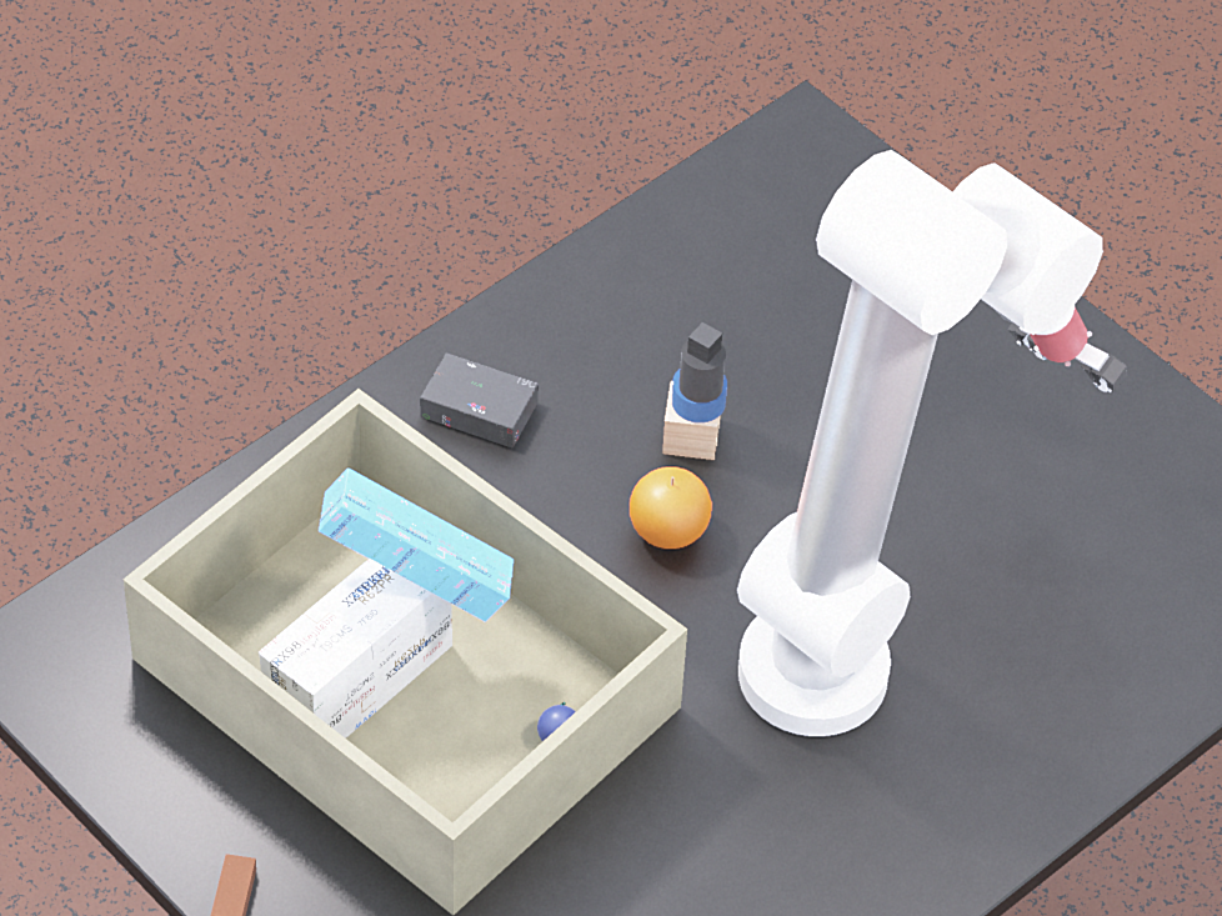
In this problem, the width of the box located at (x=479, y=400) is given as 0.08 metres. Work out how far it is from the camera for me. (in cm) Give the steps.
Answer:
Real span = 8.0 cm, as given
Endpoints: (467, 432), (489, 367)
Apparent span = √((489 - 467)² + (432 - 367)²) = 69 px
Focal length ≈ 3780 px
Depth = focal length × real span / apparent span = 3780 × 8.0 / 69 = 438.3 cm
